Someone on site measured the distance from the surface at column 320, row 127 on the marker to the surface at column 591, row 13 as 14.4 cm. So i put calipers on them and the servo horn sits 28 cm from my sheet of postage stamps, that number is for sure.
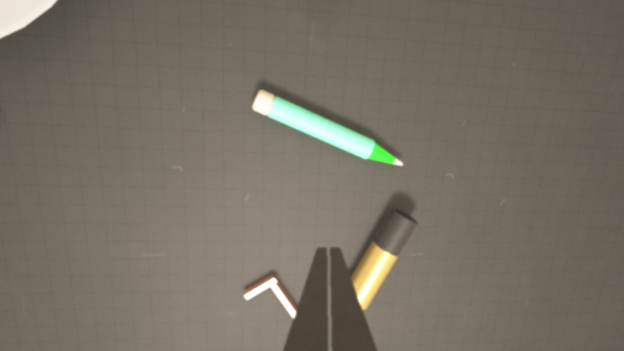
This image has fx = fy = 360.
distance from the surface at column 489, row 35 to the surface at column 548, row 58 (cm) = 3.4
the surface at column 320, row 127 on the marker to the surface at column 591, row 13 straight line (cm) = 14.4
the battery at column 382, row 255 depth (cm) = 17.7
